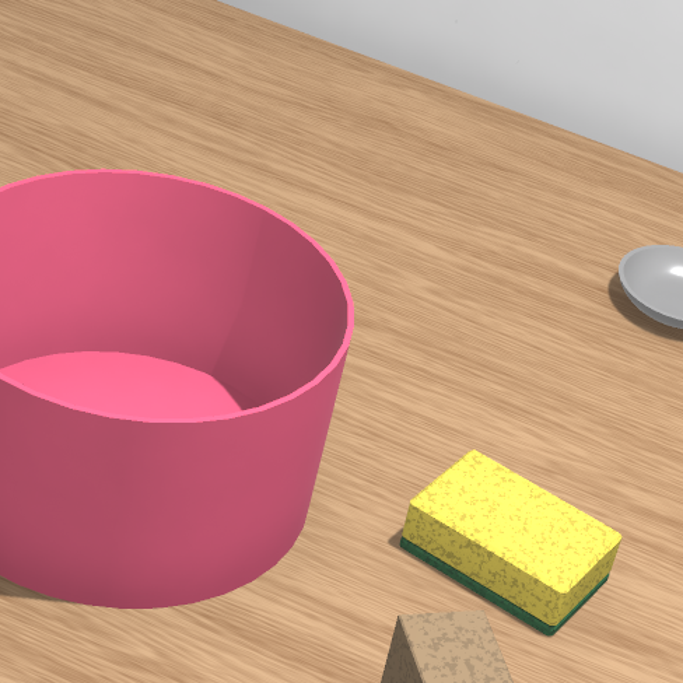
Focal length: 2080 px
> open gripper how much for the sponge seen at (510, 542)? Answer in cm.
around 6.4 cm
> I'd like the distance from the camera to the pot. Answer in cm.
around 110.5 cm
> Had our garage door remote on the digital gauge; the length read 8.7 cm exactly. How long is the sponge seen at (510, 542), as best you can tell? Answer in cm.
around 9.8 cm
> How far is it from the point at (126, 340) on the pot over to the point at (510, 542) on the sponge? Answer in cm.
around 24.4 cm
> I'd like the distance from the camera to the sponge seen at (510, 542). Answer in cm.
around 100.5 cm
